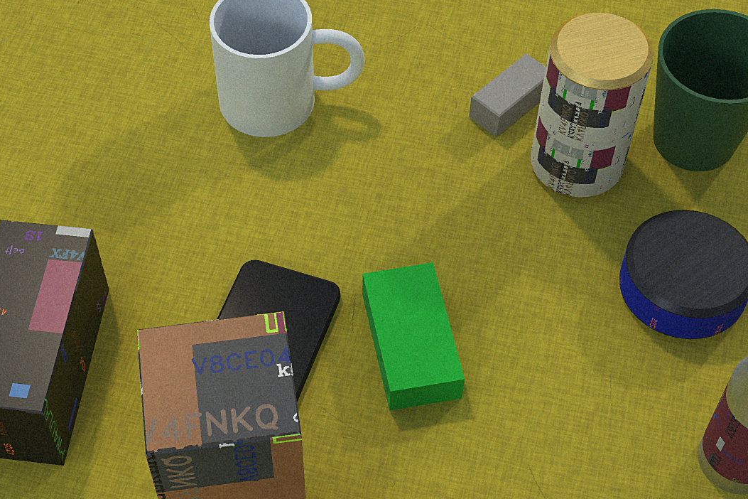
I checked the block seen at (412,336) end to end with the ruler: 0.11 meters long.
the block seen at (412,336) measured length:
0.11 meters
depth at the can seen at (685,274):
1.051 meters
